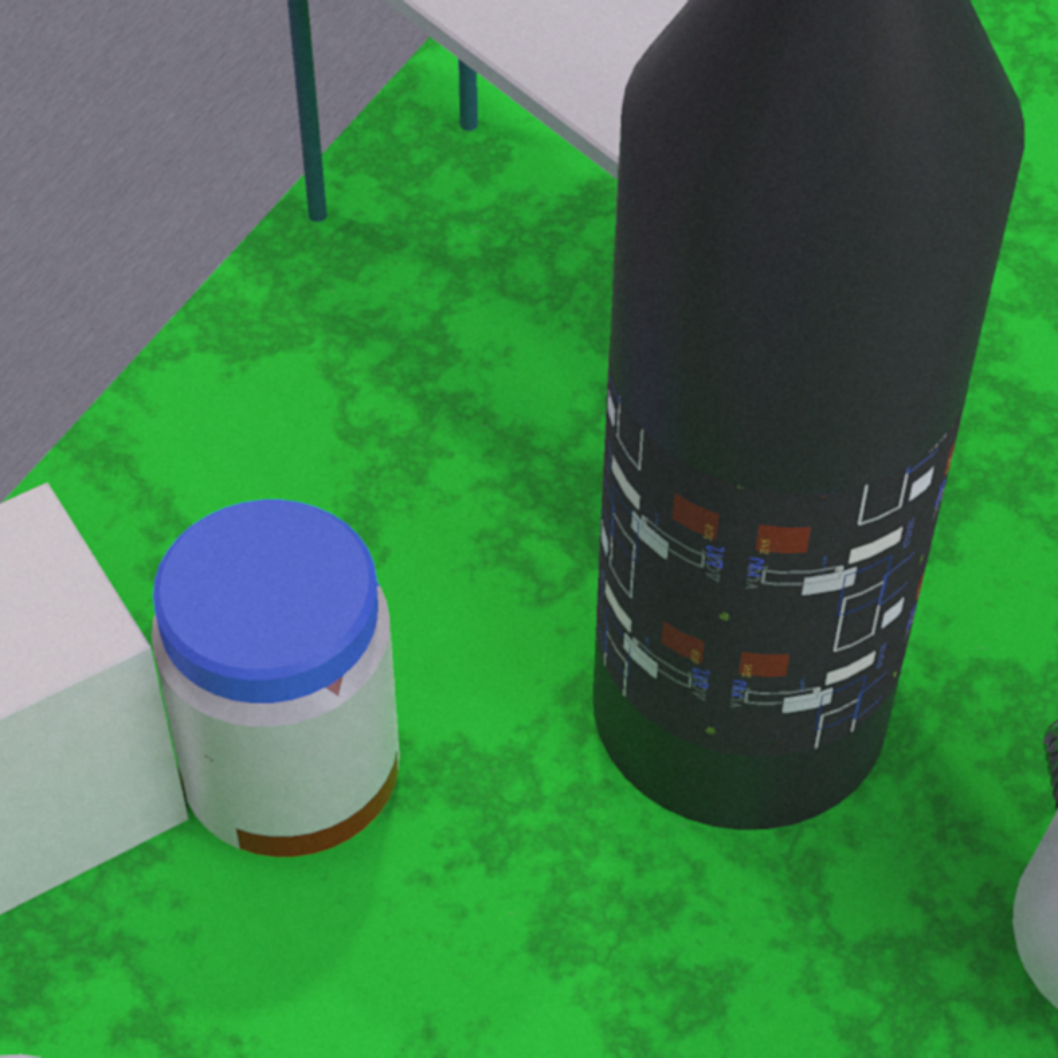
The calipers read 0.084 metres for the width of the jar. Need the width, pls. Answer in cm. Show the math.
True span ~ 8.4 cm (your figure)
There's nothing to calculate: the width is 8.4 cm.
